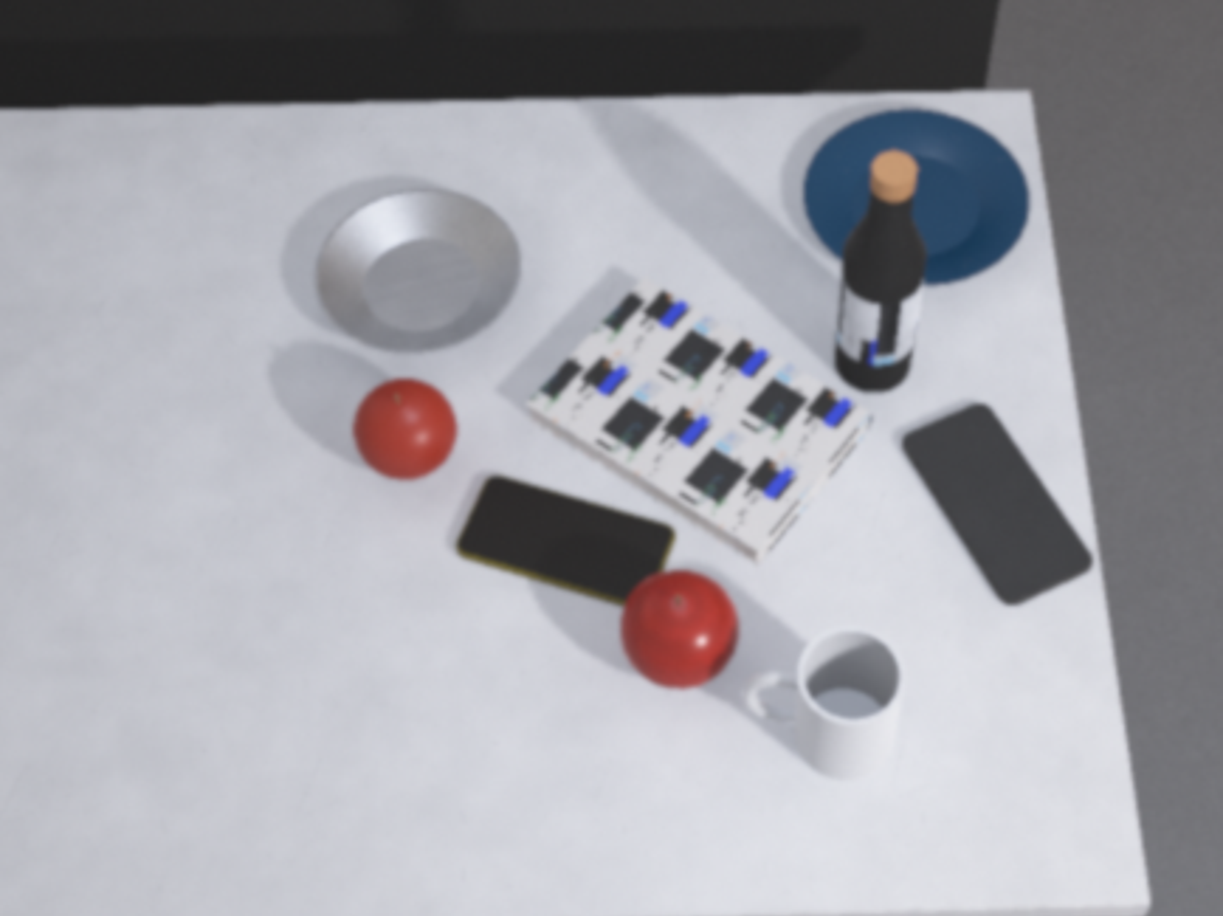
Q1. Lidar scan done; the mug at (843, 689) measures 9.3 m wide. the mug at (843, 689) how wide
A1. 9.3 m can't be right. It looks like about 0.09 m.

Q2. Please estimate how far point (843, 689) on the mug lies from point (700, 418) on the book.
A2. approx 0.24 m

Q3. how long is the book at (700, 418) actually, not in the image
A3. I'd put the book at (700, 418) at 0.22 m.

